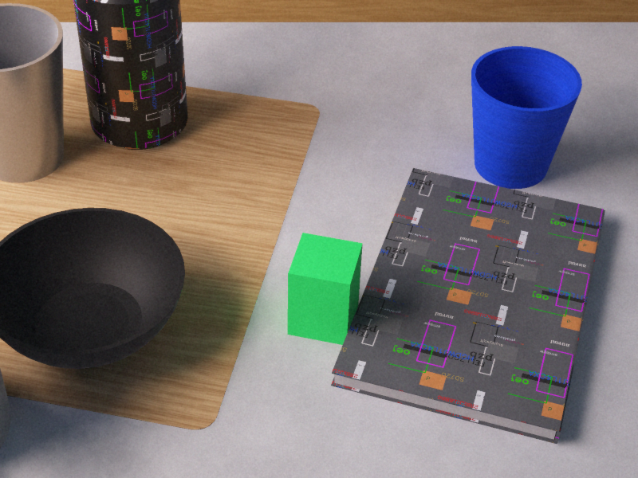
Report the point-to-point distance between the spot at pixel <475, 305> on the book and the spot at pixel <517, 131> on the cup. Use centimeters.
13.4 cm

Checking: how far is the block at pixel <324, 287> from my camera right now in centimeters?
70.3 cm

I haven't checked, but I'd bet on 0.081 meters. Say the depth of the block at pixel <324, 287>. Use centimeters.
70.3 cm

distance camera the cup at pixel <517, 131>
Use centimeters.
80.1 cm

